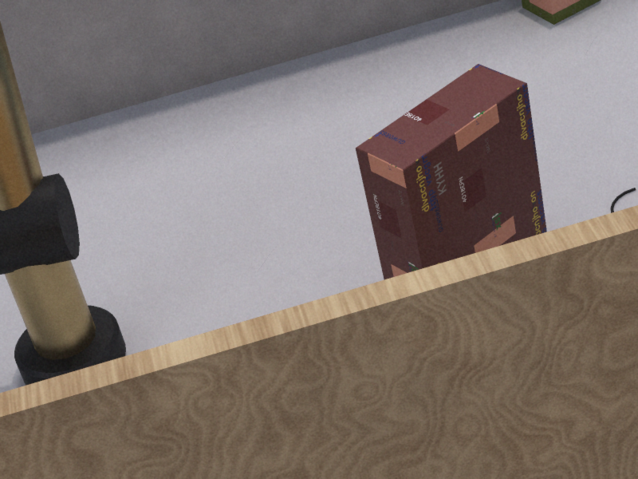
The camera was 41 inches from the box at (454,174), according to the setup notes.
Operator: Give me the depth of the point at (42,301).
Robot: 43.4 inches
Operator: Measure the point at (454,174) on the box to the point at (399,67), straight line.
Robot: 14.8 inches
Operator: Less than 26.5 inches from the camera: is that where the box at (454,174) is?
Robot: no
